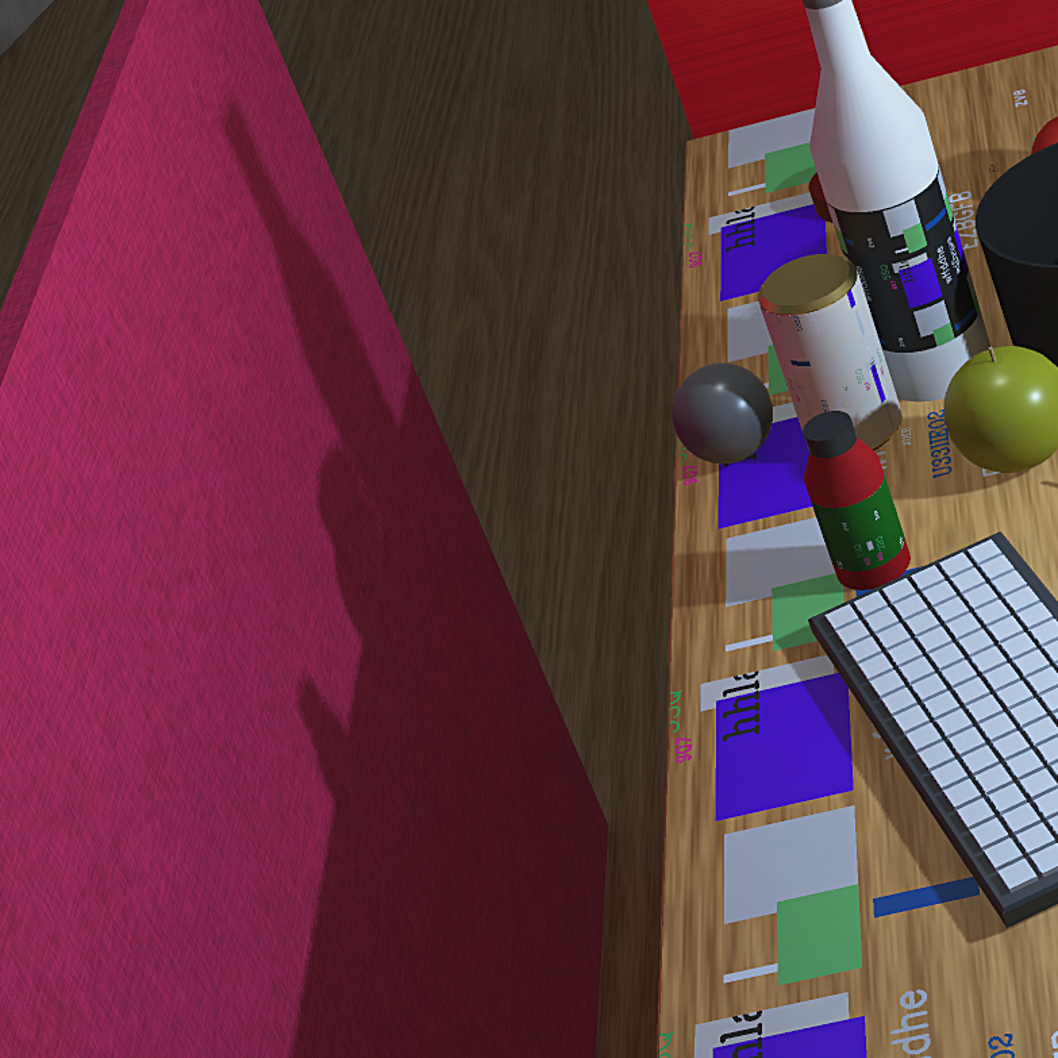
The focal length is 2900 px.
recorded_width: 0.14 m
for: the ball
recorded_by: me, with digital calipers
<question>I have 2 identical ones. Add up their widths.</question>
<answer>0.28 m</answer>
